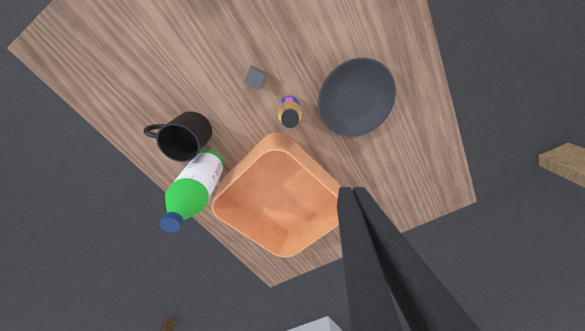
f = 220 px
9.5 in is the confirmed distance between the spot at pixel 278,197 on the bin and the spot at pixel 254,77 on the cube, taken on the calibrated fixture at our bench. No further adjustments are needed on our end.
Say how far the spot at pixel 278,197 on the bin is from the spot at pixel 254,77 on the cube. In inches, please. 9.5 in
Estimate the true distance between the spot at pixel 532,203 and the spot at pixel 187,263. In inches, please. 76.5 in
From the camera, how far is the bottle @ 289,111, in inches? 11.7 in
